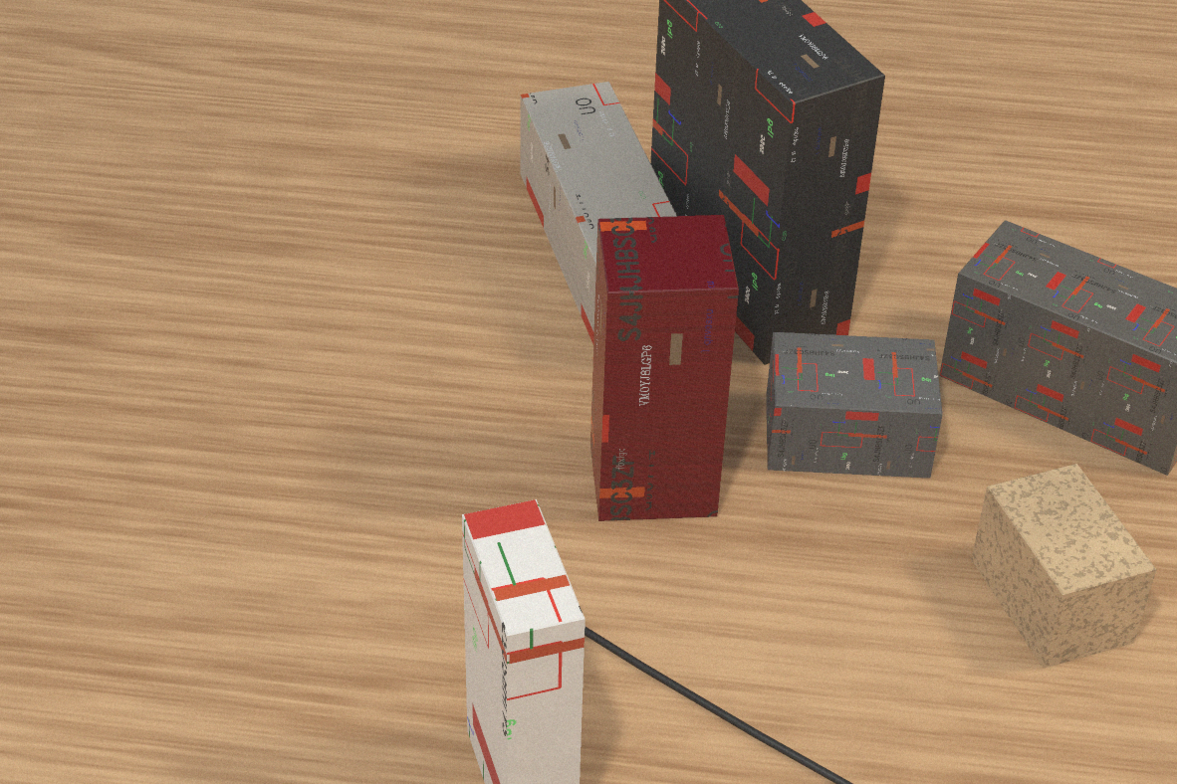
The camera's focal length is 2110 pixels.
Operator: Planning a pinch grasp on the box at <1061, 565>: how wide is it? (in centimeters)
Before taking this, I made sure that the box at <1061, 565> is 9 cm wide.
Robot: 9 cm
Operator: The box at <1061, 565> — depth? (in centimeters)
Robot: 126 cm
